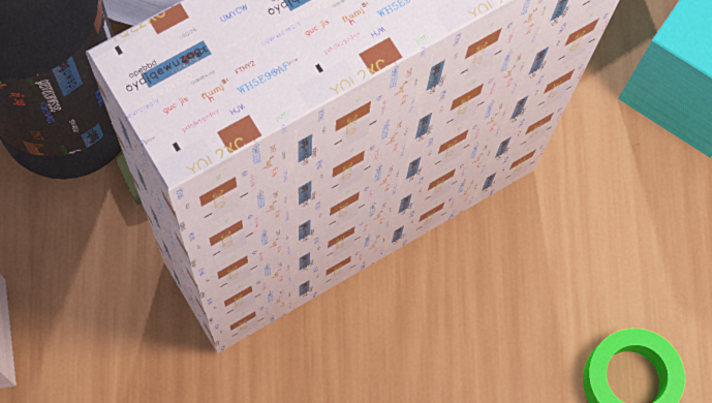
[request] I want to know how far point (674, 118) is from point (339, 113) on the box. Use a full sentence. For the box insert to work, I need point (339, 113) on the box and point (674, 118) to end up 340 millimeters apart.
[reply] The vector from point (339, 113) on the box to point (674, 118) has a length of 333 millimeters.
